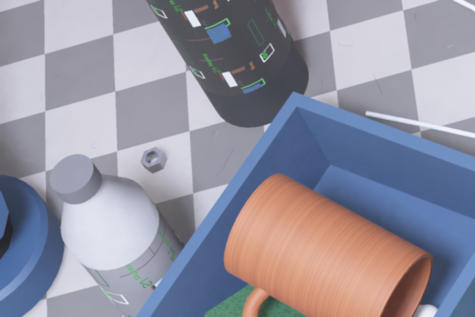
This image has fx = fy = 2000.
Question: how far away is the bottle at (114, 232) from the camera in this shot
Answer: I'd say 4.2 feet.

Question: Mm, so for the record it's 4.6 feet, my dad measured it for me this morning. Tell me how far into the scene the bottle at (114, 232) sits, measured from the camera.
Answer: Depth: 4.6 feet.

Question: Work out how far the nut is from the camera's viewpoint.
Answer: That's 5.3 feet.

